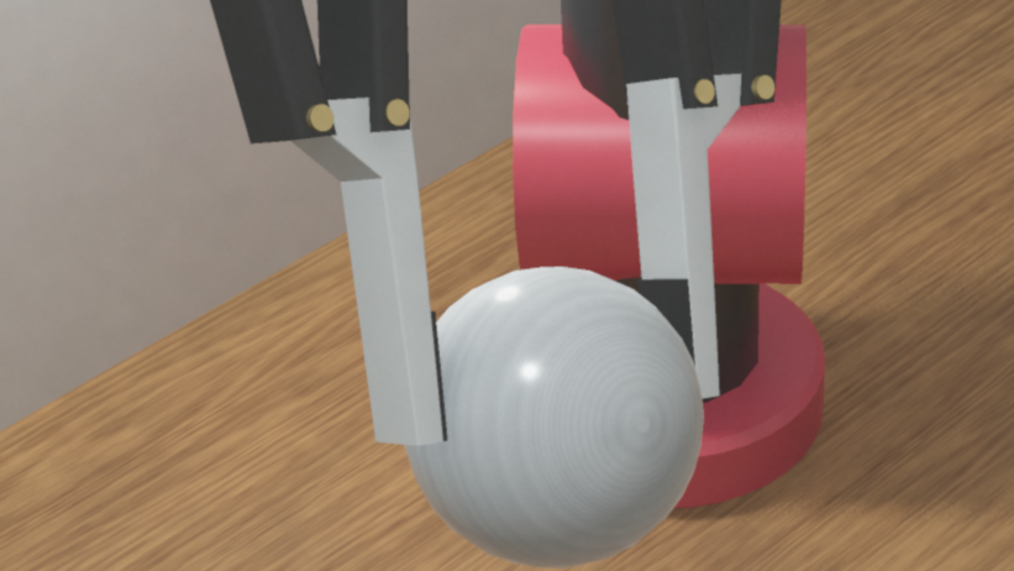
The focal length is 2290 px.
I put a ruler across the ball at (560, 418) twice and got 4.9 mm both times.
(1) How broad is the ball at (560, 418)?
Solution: That 4.9 mm doesn't fit this picture. I'd estimate 4.9 cm.
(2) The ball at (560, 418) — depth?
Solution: 40.5 cm.
